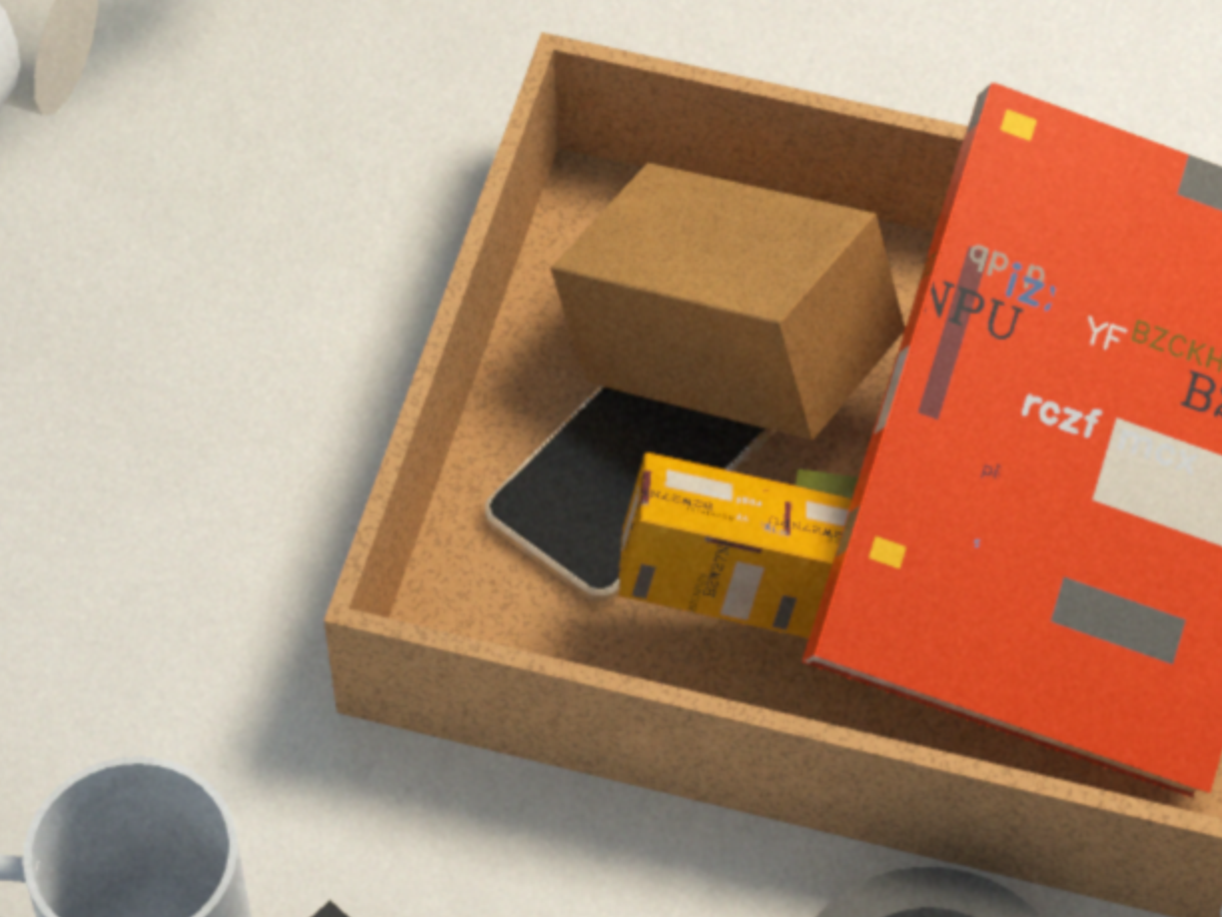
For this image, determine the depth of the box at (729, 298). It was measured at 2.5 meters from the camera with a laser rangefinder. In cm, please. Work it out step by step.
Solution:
Depth ≈ 250.0 cm (as stated)
There's nothing to calculate: the depth is 250.0 cm.
